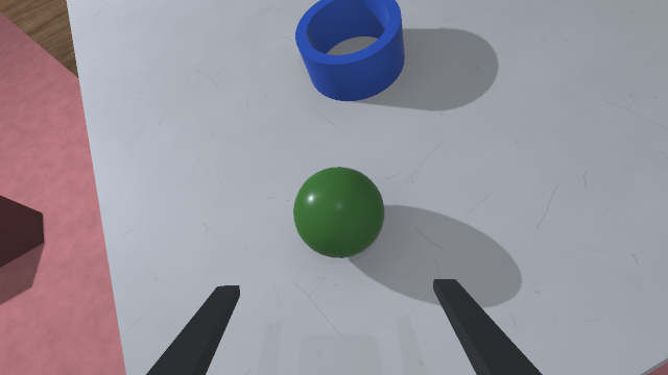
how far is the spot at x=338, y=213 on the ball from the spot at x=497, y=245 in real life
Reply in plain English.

Straight-line distance, the spot at x=338, y=213 on the ball to the spot at x=497, y=245: 12 cm.

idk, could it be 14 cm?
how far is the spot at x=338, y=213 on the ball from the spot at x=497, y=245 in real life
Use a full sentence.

The spot at x=338, y=213 on the ball and the spot at x=497, y=245 are 12 cm apart.

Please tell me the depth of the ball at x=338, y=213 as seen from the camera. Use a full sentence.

The distance between the lens and the ball at x=338, y=213 is 23 cm.

